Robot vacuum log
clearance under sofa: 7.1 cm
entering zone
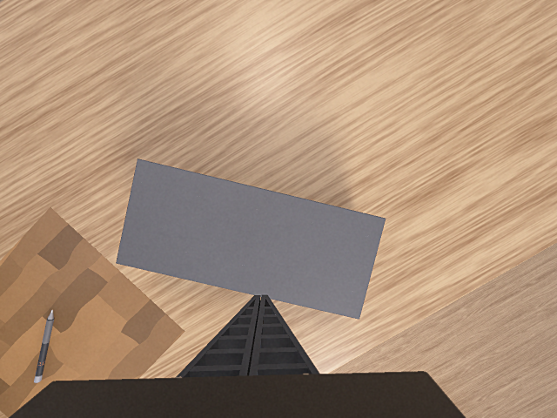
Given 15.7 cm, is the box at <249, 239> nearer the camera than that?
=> nope
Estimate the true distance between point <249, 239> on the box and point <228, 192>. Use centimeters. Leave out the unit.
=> 4.9
